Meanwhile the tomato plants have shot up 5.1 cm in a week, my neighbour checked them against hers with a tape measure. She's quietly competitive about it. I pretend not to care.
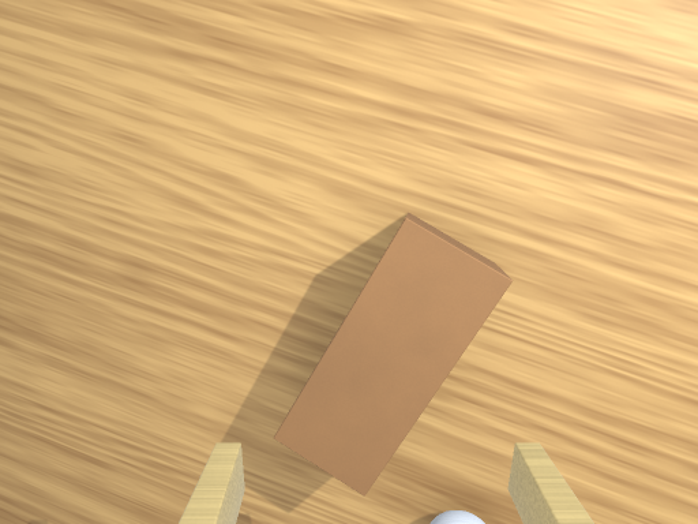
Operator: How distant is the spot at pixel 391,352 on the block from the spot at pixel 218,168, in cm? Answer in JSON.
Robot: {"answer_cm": 13.2}
